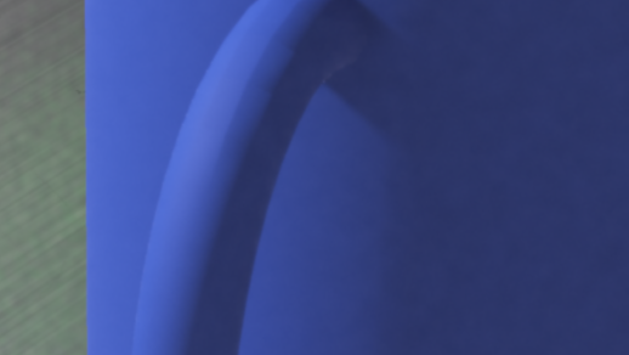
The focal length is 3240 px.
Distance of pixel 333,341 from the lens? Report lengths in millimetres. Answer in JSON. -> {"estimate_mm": 336}
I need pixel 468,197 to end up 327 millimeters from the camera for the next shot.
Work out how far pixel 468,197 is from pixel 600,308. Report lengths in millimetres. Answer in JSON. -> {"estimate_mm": 22}
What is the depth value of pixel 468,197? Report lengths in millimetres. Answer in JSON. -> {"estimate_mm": 323}
